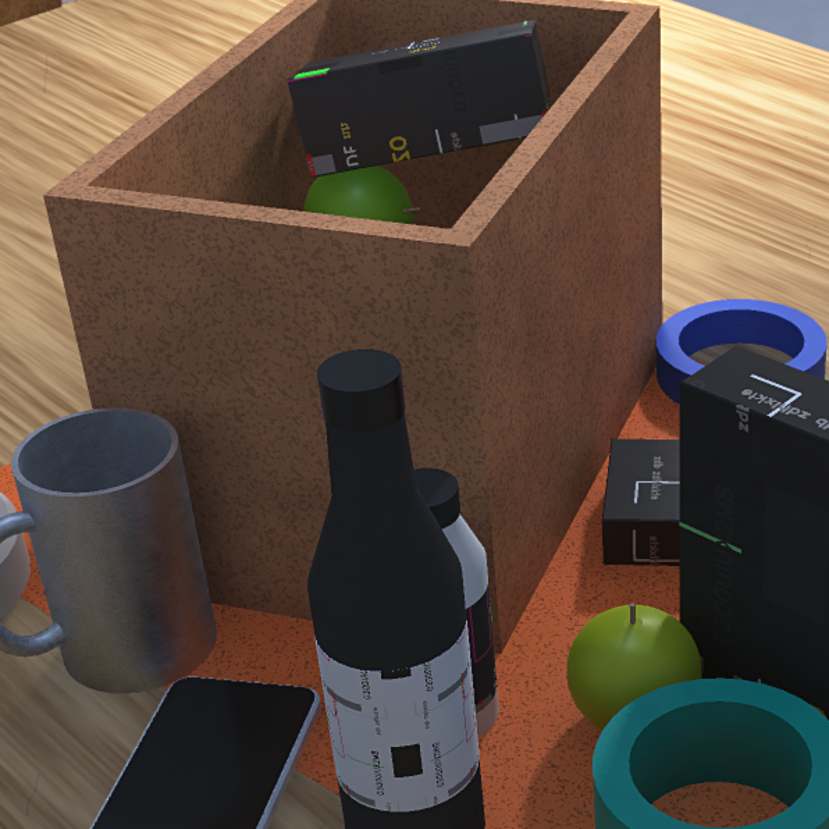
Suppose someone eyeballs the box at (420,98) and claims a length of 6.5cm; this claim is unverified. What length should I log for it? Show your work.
Depth ≈ 90.4 cm
Opposite edges: (298, 122), (545, 75)
Apparent span = √((545 − 298)² + (122 − 75)²) = 251 px
Focal length ≈ 1760 px
Real span = depth × apparent span / focal length = 90.4 × 251 / 1760 = 12.9 cm
